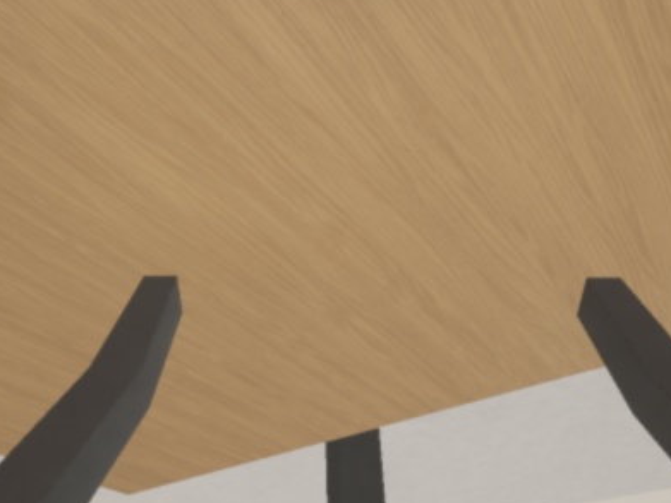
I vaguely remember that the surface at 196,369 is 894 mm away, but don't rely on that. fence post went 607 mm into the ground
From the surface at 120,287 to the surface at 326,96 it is 287 mm.
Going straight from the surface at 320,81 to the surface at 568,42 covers 153 mm.
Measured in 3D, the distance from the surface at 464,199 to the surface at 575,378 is 2496 mm.
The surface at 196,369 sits 698 mm from the camera.
